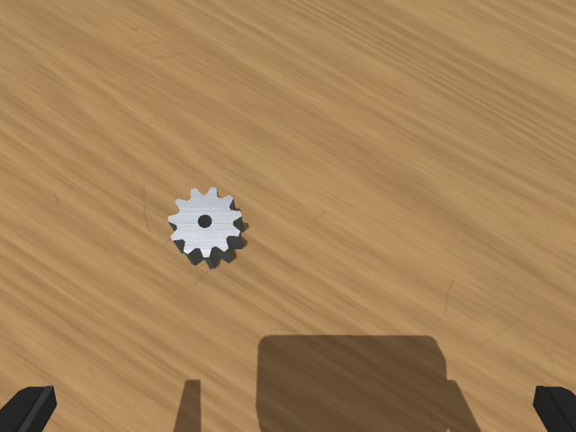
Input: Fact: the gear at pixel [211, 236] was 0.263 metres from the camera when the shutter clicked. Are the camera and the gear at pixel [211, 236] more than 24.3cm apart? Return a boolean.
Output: True
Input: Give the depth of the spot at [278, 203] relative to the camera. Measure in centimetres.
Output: 29.6cm
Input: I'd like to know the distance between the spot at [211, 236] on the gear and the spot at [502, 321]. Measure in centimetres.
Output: 14.9cm
